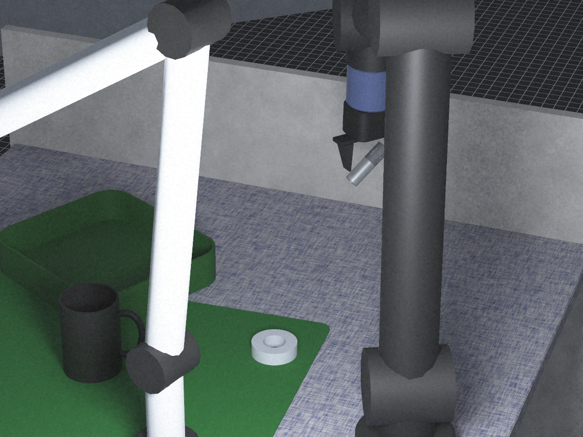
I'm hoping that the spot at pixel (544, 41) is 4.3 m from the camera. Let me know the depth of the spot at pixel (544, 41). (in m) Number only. 5.01
